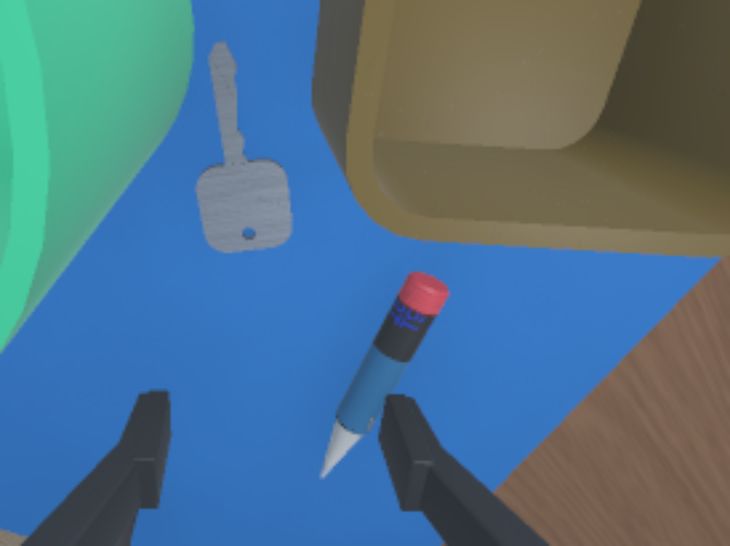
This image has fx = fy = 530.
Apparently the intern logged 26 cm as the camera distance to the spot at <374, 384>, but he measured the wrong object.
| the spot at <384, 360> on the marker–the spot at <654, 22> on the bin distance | 11 cm |
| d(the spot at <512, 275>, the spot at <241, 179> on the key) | 9 cm |
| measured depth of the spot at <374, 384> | 17 cm |
